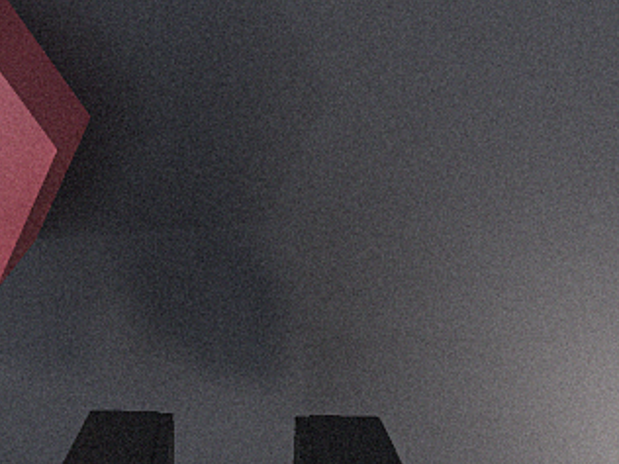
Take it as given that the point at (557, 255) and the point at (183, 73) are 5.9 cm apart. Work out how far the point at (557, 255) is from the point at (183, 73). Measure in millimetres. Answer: The Euclidean distance from the point at (557, 255) to the point at (183, 73) measures 59 millimeters.
